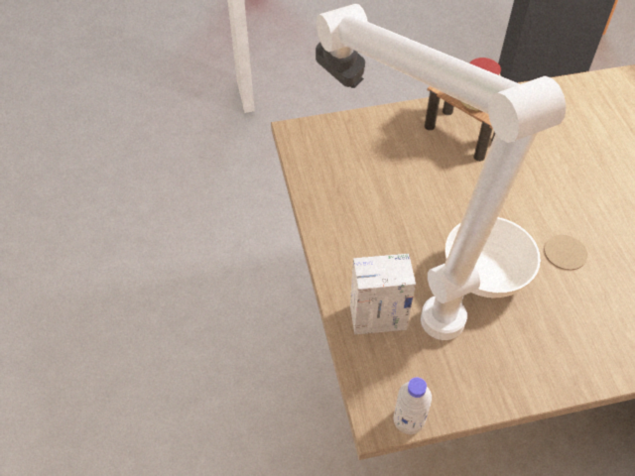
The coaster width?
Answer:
0.09 metres.
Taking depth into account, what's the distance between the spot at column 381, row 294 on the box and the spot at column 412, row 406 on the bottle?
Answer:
0.2 metres.
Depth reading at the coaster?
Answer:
1.51 metres.
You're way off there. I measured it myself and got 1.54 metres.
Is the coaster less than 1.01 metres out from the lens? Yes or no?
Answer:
No.
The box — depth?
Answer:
1.32 metres.
